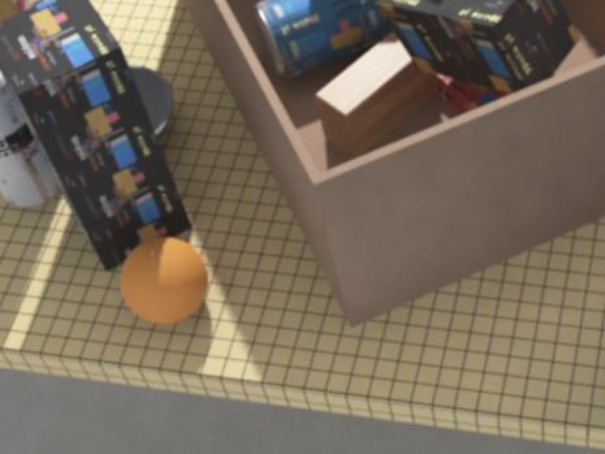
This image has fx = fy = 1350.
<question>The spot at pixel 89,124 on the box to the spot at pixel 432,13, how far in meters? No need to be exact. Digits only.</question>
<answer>0.25</answer>
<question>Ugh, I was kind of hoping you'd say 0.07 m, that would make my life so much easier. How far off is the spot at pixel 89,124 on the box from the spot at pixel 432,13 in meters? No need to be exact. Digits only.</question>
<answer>0.25</answer>
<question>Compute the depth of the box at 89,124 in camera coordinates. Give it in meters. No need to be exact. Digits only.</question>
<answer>0.94</answer>
